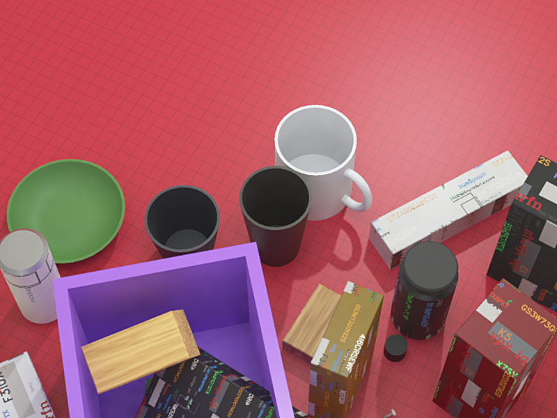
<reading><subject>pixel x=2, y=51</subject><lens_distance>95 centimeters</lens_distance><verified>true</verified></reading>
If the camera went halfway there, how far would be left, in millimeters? 475 millimeters
